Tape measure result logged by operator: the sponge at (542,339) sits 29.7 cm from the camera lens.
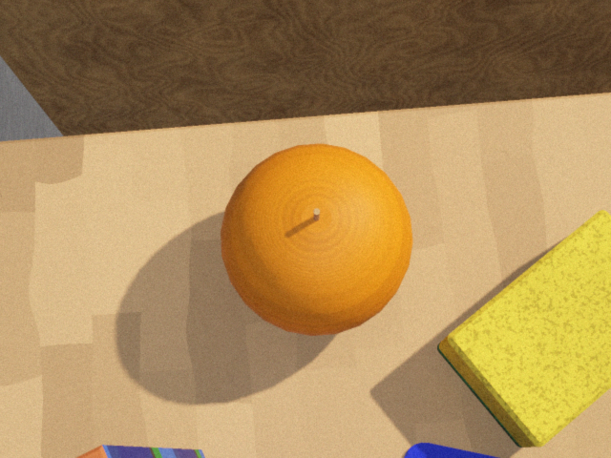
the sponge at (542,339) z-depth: 29.7 cm
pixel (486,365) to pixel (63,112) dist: 41.5 cm
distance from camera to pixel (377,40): 55.8 cm
